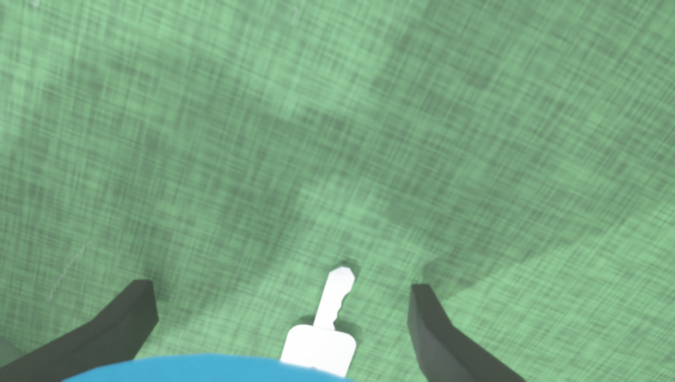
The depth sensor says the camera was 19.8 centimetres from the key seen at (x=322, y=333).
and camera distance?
19.8 centimetres

